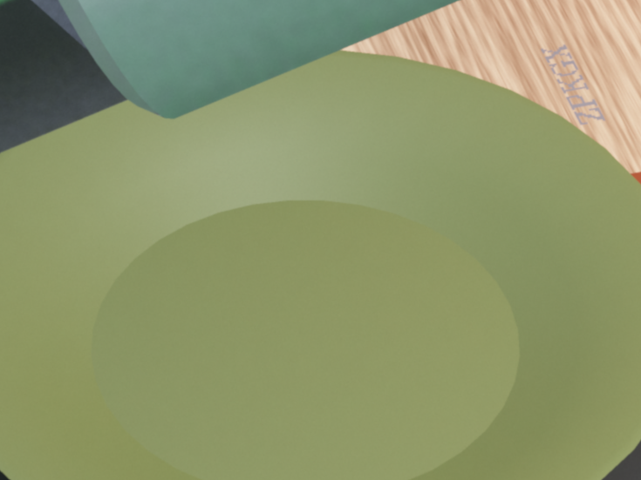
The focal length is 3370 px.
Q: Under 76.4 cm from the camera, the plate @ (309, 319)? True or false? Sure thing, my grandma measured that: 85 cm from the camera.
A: false
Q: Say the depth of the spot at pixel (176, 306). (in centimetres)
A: 85.3 cm
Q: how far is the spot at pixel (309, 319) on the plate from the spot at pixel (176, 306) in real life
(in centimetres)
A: 3.4 cm
